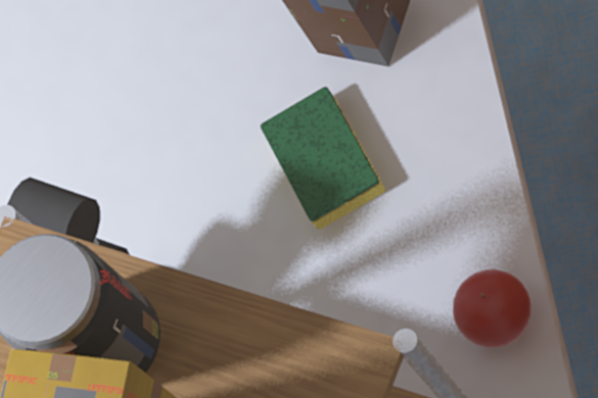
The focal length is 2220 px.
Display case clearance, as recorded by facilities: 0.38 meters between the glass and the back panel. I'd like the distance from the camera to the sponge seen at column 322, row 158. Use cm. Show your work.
Real size ≈ 7.4 cm
Edges: (287, 177), (356, 139)
Apparent size = √((356 − 287)² + (177 − 139)²) = 79 px
Distance from the camera = focal length × real size ÷ apparent size = 2220 × 7.4 ÷ 79 = 207.9 cm
